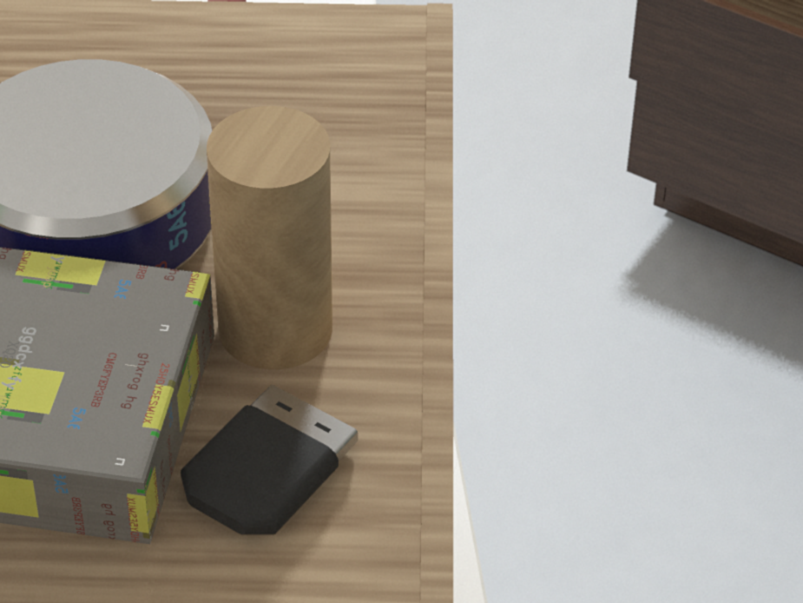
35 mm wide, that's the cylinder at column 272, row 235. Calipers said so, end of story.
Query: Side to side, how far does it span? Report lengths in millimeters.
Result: The answer is 35 mm.
